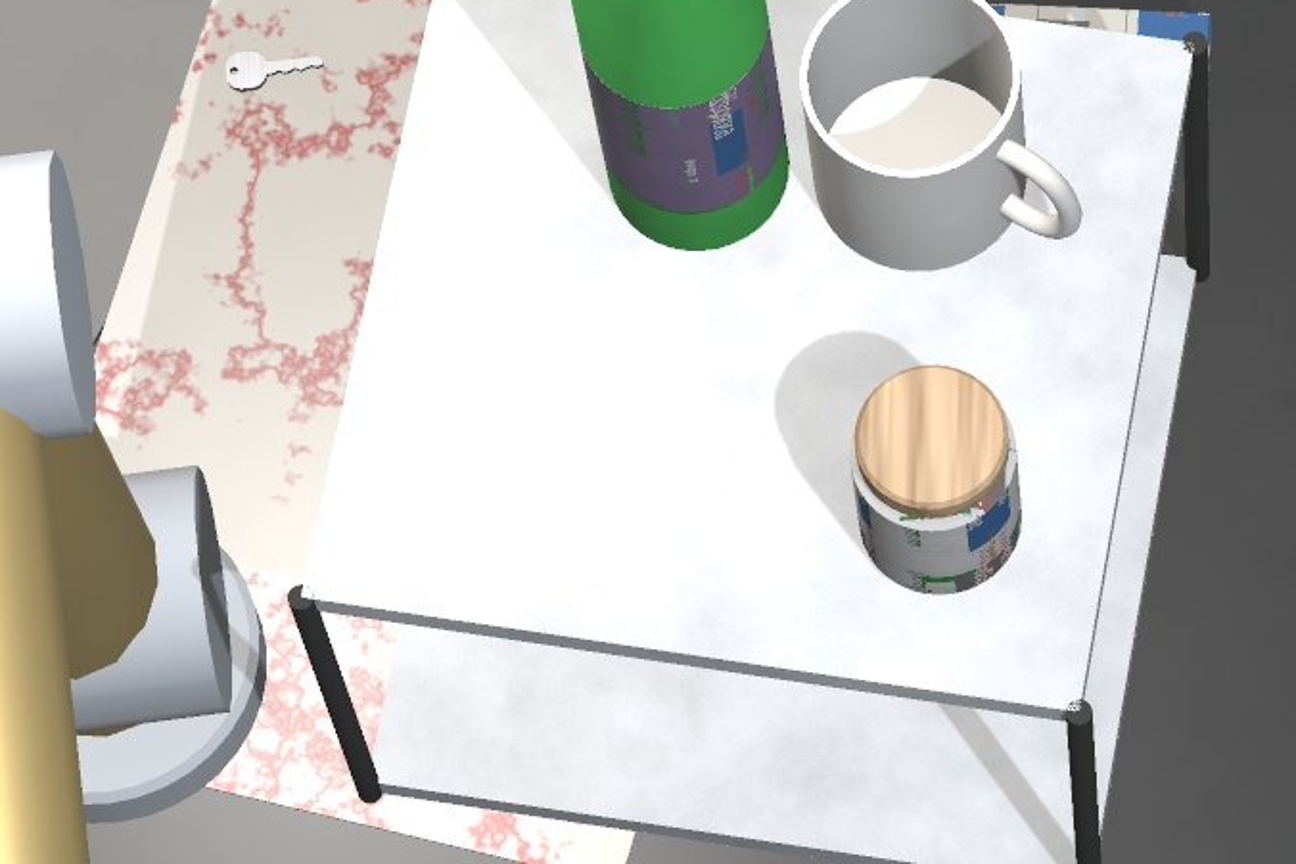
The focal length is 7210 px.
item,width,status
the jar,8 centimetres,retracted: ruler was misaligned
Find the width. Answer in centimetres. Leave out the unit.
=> 7
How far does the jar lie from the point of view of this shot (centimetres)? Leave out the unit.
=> 285
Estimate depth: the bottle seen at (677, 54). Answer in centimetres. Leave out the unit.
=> 282
